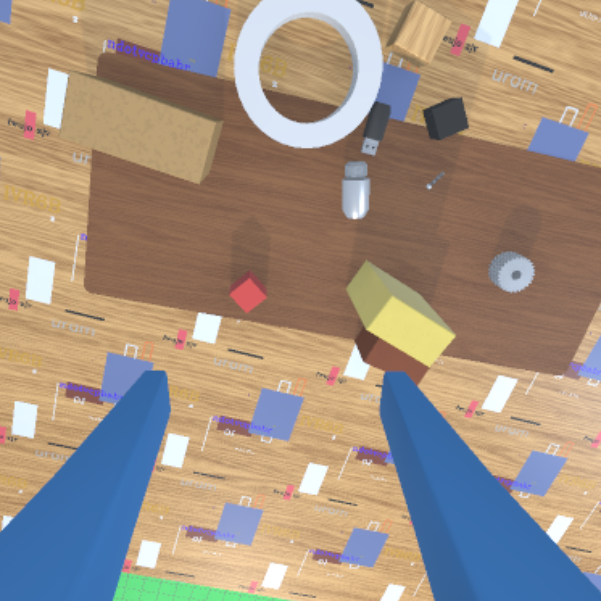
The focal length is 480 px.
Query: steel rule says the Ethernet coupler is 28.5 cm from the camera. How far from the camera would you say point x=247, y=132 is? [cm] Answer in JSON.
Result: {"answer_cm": 40.2}
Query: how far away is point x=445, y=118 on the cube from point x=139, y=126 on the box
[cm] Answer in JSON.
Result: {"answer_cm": 23.5}
